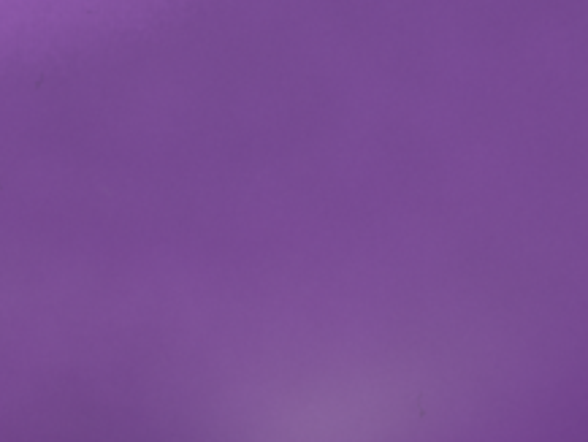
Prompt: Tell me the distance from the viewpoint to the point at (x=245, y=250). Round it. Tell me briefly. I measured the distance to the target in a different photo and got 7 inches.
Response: Depth: 6 inches.

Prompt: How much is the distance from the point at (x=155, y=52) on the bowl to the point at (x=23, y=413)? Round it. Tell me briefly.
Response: 2 inches or so.

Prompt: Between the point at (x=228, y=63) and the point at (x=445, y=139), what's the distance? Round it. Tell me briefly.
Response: approx 1 inch

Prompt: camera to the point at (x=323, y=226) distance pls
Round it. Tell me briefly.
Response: 6 inches or so.

